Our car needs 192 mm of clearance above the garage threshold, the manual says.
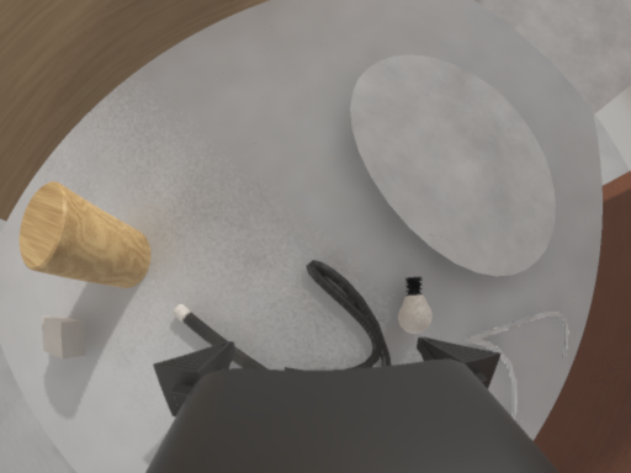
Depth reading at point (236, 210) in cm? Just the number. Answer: 17.1
